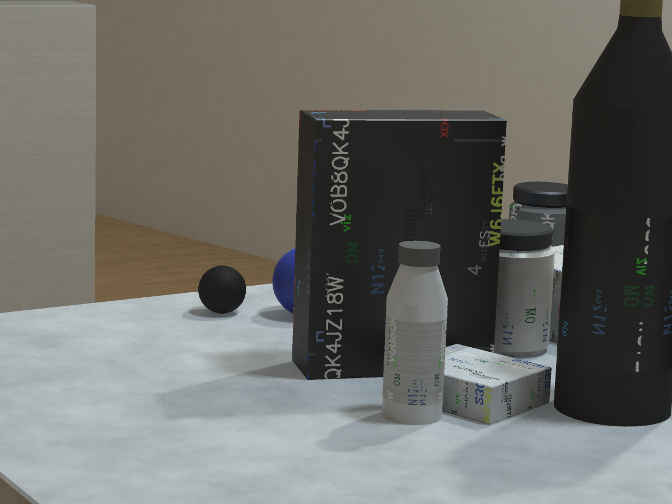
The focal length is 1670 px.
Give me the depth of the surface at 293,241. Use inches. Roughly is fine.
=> 205
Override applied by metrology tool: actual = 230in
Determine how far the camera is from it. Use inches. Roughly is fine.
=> 230
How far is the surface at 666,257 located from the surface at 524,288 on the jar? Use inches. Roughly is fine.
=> 9
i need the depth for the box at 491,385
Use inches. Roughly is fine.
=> 54
